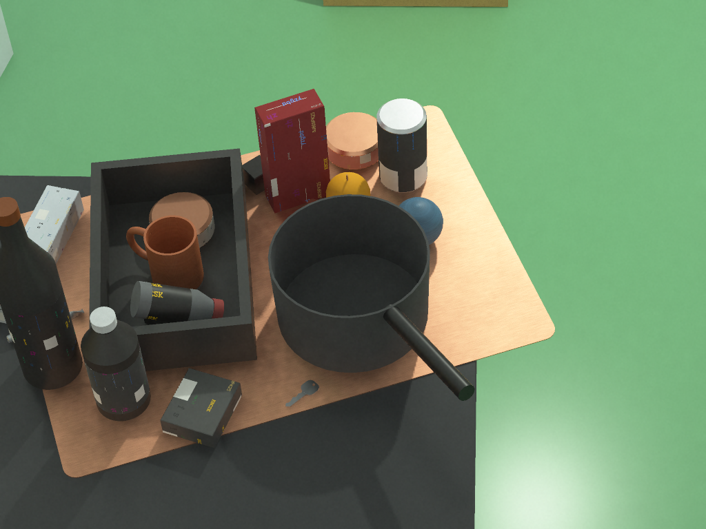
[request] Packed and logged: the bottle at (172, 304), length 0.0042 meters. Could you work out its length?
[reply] That 0.0042 meters doesn't fit this picture. I'd estimate 0.12 meters.
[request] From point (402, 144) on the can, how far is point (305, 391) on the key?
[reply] About 0.36 meters apart.
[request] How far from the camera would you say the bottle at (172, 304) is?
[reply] Maybe 2.06 meters.
